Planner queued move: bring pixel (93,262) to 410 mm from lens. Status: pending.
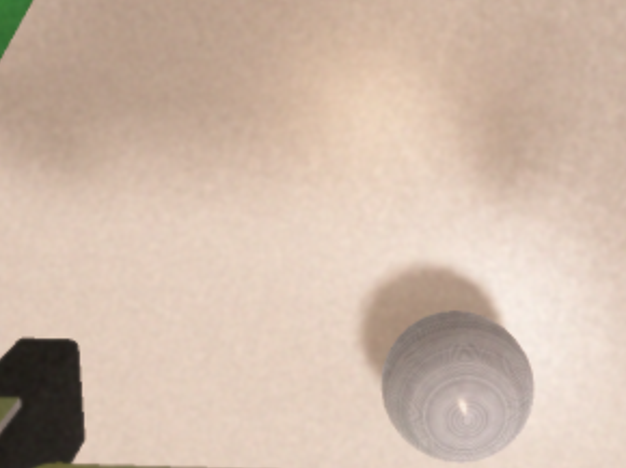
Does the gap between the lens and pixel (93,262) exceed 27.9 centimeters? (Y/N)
N
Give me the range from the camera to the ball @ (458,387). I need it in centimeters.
around 18.7 centimeters
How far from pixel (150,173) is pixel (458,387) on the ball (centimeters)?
around 10.1 centimeters
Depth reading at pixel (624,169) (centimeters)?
around 21.1 centimeters
